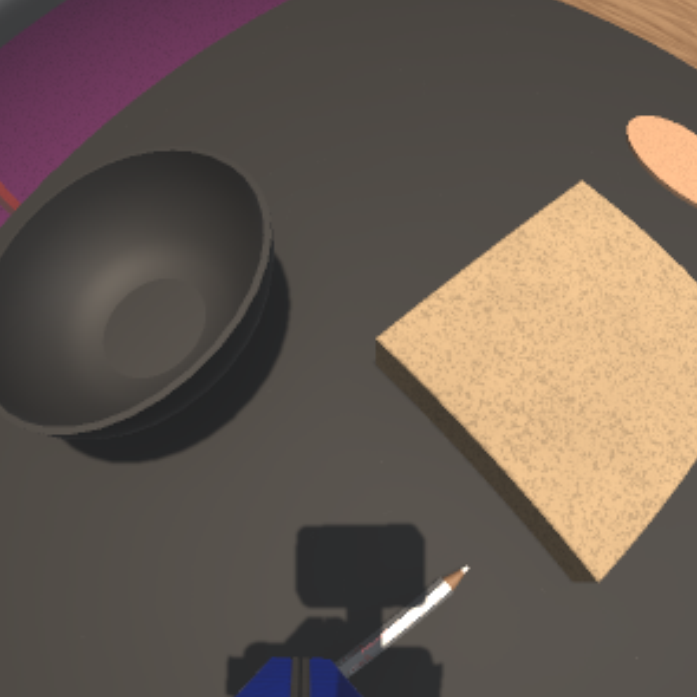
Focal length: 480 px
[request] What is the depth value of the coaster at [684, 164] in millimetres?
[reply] 288 mm
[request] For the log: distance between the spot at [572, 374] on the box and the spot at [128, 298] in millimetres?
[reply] 228 mm
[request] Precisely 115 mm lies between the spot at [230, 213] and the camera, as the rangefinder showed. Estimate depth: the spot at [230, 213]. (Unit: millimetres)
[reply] 115 mm
